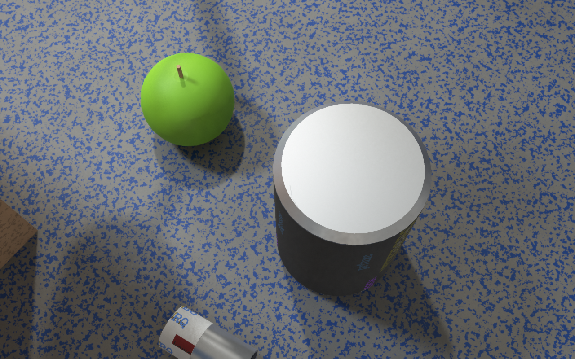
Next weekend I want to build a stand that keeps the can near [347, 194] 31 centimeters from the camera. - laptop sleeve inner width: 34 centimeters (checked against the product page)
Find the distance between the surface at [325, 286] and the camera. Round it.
That's 34 centimeters.

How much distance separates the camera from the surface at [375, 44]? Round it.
44 centimeters or so.

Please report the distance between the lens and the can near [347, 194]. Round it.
The depth is 27 centimeters.

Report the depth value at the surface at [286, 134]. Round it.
Depth: 28 centimeters.

